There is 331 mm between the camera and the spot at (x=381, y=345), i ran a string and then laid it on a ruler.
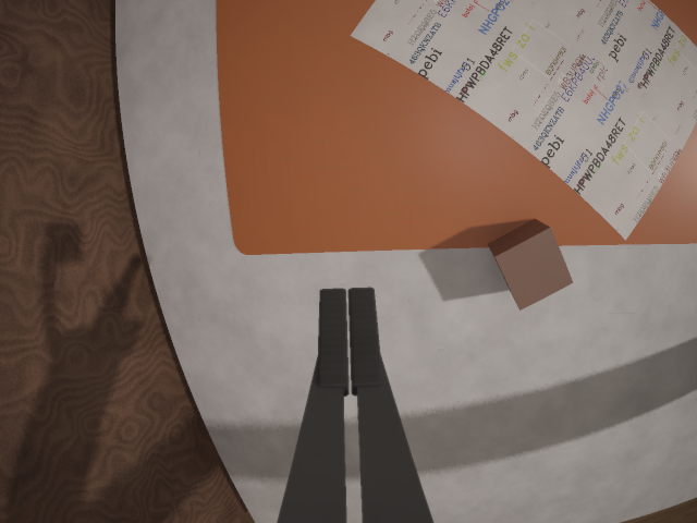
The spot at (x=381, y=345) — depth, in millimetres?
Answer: 331
